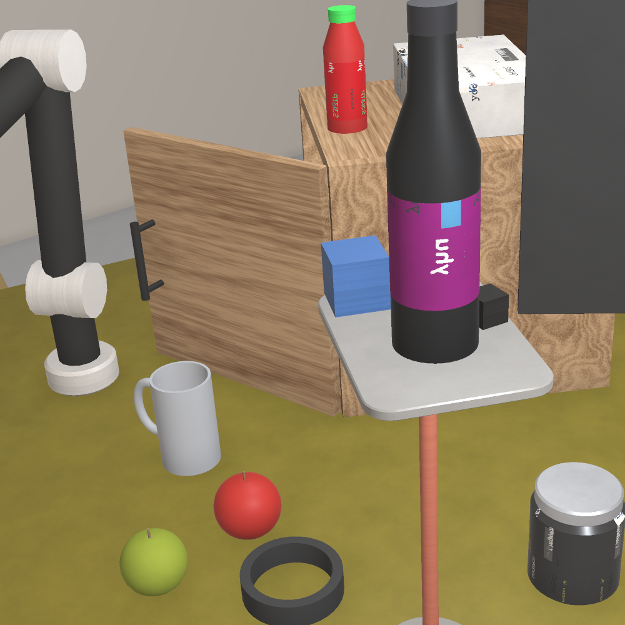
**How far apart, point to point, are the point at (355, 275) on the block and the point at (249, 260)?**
17.8 inches

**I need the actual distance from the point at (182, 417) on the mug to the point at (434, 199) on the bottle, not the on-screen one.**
21 inches

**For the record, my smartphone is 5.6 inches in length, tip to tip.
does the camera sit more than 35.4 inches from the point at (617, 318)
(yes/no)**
yes

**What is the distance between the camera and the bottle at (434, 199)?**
25.2 inches

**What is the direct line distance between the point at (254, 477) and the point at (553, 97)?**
18.8 inches

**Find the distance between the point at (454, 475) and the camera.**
43.3 inches

